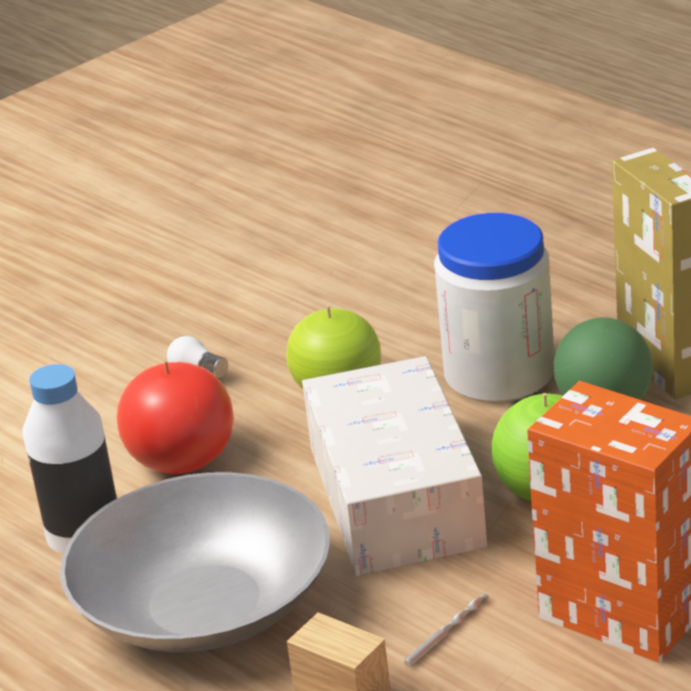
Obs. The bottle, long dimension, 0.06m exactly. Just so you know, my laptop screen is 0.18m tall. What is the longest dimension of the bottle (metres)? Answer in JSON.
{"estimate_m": 0.06}
